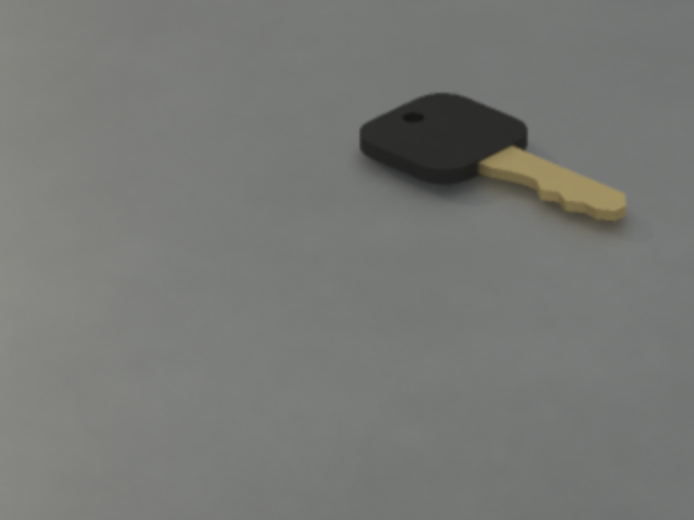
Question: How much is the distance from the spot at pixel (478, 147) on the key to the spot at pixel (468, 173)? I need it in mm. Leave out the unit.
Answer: 7

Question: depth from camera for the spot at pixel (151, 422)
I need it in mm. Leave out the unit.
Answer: 578

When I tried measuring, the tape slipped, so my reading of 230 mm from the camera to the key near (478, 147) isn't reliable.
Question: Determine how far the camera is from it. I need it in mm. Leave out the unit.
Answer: 652

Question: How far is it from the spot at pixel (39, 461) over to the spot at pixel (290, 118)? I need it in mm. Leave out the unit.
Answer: 121

